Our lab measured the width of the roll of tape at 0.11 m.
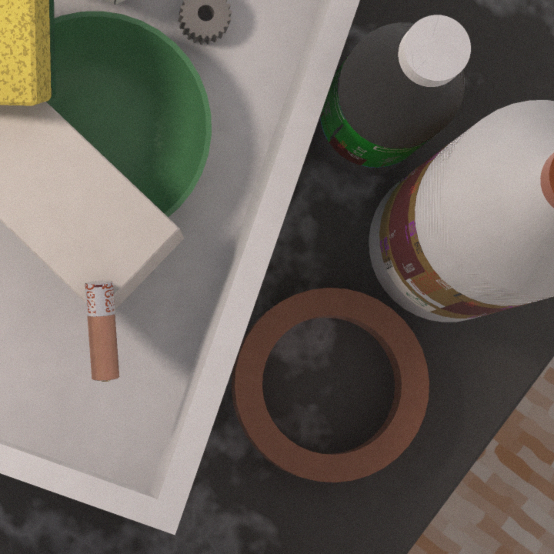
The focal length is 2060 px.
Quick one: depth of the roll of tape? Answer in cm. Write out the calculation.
Actual size: about 11.0 cm (as stated)
Endpoints: (242, 429), (418, 342)
Size in pixels = sqrt((418 - 242)^2 + (429 - 342)^2) = 196 px
Distance from the camera = focal length * actual size / size in pixels = 2060 * 11.0 / 196 = 115.6 cm
